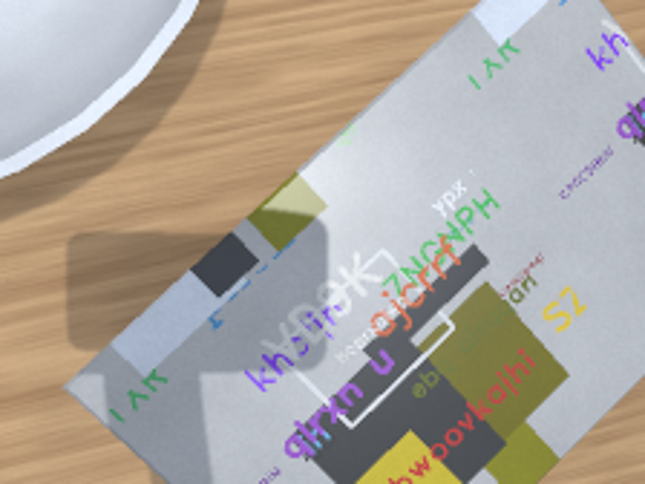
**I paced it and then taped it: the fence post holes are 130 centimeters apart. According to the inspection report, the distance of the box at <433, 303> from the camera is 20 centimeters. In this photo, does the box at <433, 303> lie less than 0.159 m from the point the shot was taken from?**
No

